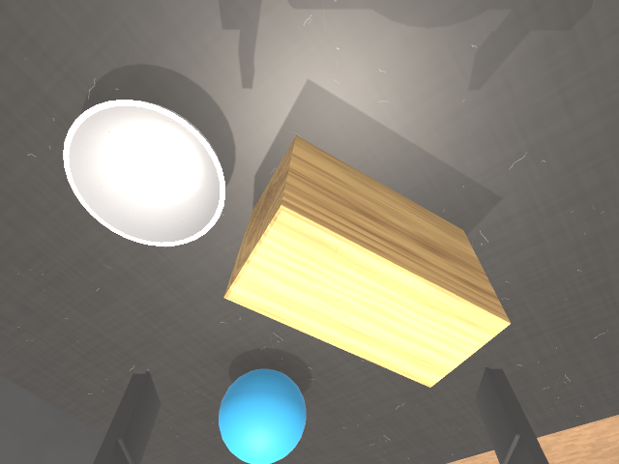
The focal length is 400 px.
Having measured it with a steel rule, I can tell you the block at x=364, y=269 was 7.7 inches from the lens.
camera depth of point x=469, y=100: 9.5 inches.
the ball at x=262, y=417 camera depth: 12.8 inches.
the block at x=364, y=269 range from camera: 7.7 inches.
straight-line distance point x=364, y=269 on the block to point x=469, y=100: 5.1 inches.
